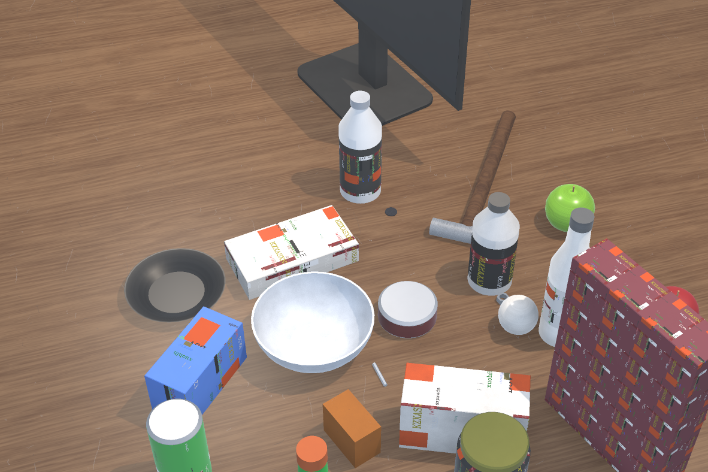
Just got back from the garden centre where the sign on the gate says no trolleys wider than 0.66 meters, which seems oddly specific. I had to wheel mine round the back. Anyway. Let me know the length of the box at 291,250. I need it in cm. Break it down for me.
Distance from the camera ≈ 160.0 cm
Edges: (233, 271), (349, 230)
Span in pixels = √((349 - 233)² + (271 - 230)²) = 123 px
Focal length ≈ 1080 px
Physical span = distance from the camera · span in pixels / focal length = 160.0 · 123 / 1080 = 18.2 cm
